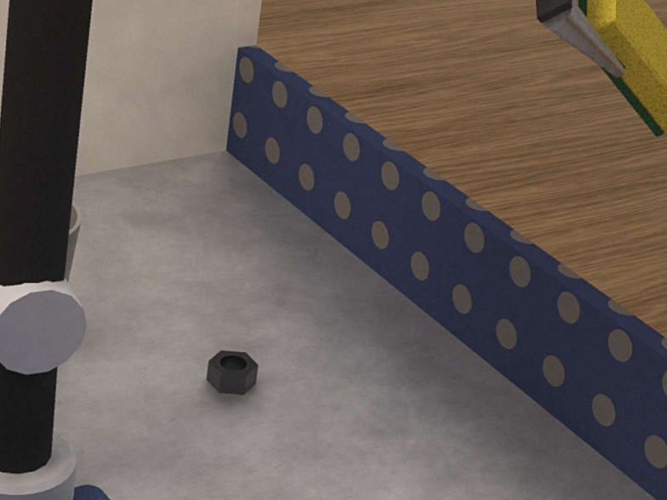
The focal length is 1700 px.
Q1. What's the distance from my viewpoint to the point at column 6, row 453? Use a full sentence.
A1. The point at column 6, row 453 sits 42.1 in from the camera.

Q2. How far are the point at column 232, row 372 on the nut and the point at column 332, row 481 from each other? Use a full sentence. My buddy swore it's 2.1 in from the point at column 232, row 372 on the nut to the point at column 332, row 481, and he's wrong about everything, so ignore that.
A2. From the point at column 232, row 372 on the nut to the point at column 332, row 481 it is 4.9 in.

